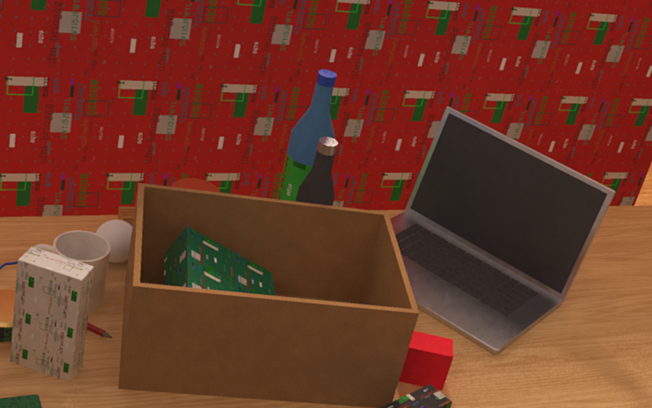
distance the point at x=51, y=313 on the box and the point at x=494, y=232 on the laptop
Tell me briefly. Roughly 0.84 meters in a straight line.
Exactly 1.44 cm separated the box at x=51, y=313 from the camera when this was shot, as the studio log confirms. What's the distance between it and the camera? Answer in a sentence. It looks closer to 1.44 meters, so I'd double-check that 1.44 cm.
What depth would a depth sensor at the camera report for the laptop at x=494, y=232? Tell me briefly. Roughly 1.96 meters.
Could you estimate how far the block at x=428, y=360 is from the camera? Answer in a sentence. The depth is 1.61 meters.
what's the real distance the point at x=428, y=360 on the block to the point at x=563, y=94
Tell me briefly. Estimated: 0.97 meters.
